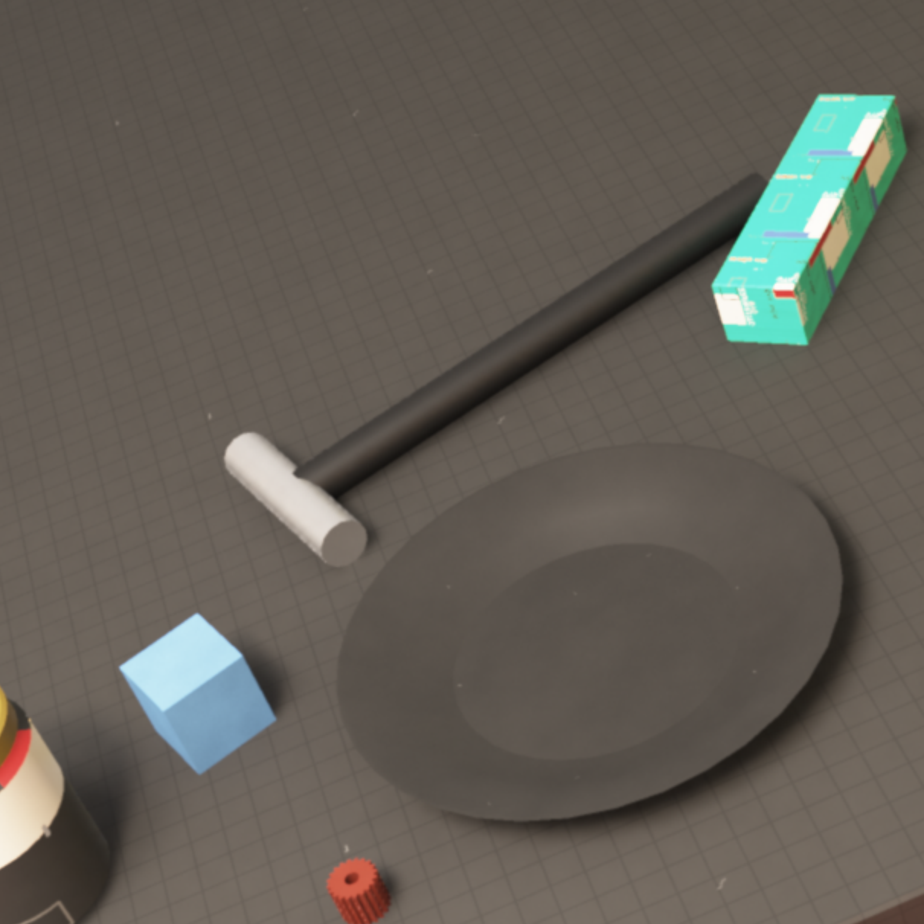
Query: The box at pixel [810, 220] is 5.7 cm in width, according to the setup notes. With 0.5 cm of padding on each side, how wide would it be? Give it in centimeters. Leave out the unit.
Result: 6.7
